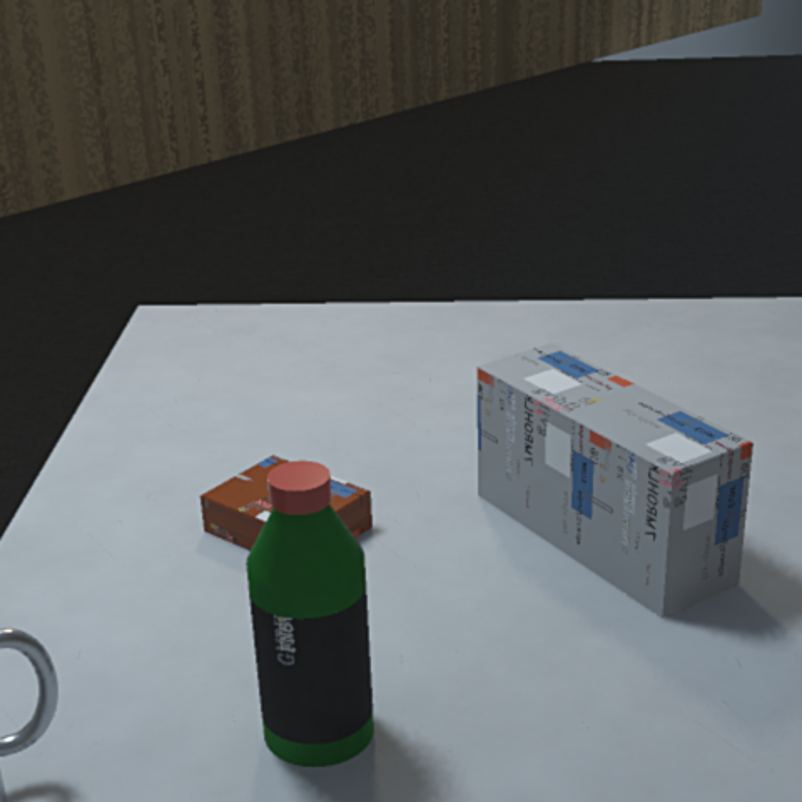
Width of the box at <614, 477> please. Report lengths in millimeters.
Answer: ~111 mm
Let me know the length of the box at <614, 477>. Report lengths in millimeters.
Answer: ~192 mm
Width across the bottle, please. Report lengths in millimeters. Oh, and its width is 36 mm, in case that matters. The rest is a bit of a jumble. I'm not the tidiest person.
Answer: 36 mm
